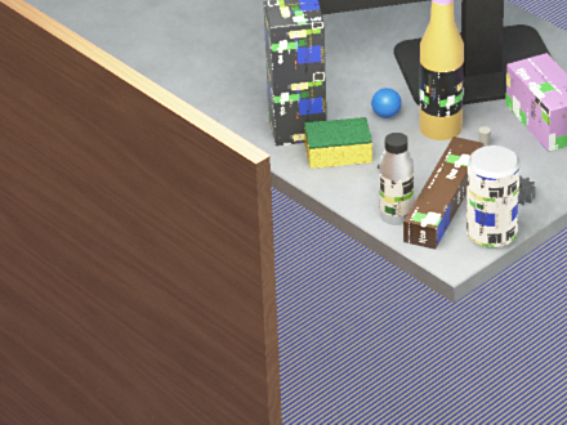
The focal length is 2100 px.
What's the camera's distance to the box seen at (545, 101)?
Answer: 2.86m
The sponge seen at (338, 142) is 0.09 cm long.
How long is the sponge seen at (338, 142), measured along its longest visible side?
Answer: It looks closer to 0.09m, so I'd double-check that 0.09 cm.
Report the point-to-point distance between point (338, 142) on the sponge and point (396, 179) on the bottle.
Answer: 0.16m
